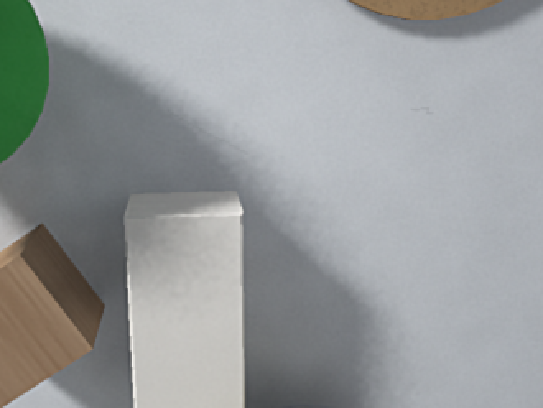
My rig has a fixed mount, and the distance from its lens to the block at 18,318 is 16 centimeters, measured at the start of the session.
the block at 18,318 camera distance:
16 centimeters
